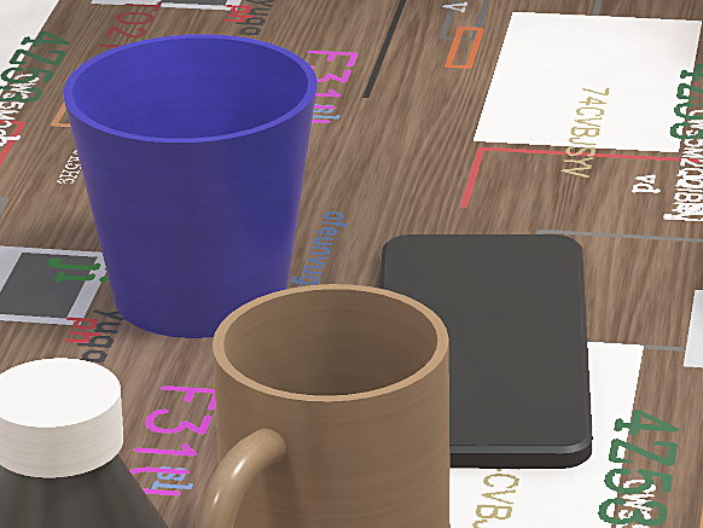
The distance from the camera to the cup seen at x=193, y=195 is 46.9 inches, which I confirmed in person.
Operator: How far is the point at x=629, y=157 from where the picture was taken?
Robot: 53.7 inches
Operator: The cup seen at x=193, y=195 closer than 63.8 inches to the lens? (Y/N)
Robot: Y
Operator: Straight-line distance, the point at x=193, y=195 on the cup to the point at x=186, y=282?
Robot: 1.6 inches
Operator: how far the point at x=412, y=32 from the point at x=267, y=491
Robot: 19.6 inches
